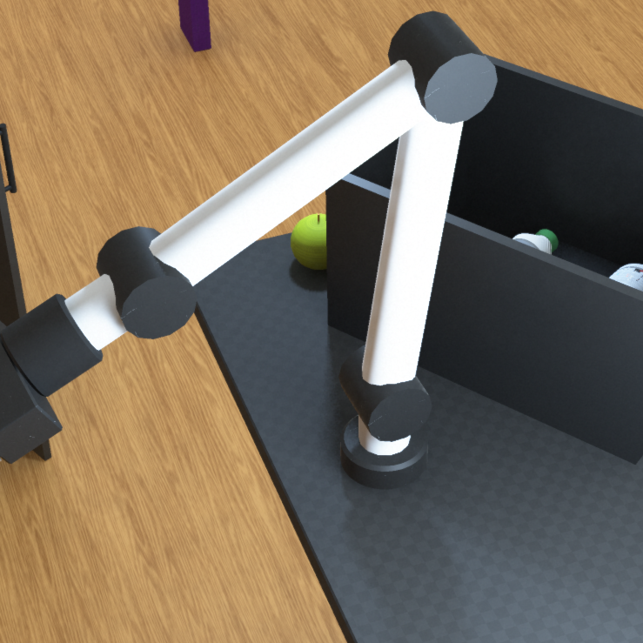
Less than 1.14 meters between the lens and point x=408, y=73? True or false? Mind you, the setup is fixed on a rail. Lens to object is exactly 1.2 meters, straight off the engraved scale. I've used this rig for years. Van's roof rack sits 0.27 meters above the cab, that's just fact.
False
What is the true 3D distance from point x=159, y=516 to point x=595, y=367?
I get 0.99 meters.
